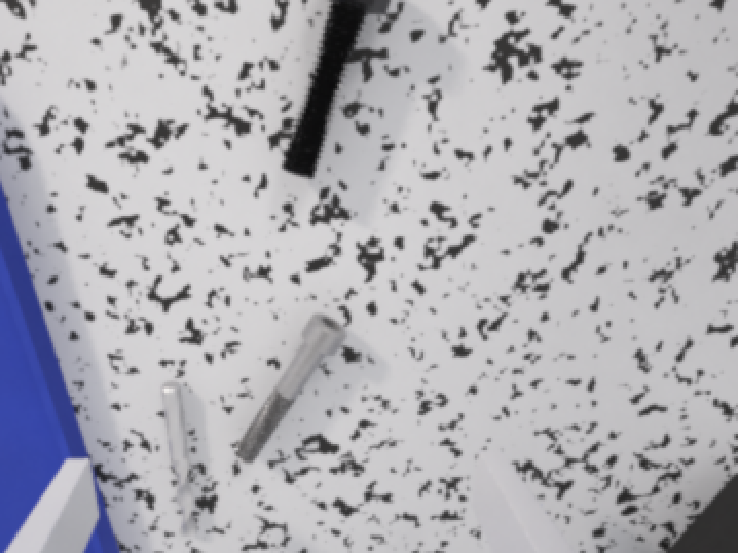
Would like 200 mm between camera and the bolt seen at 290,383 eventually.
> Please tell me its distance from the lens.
Approximately 166 mm.
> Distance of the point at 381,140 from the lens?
Approximately 155 mm.
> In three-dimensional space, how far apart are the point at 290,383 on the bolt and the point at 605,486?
Approximately 122 mm.
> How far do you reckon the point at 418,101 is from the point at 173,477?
Approximately 147 mm.
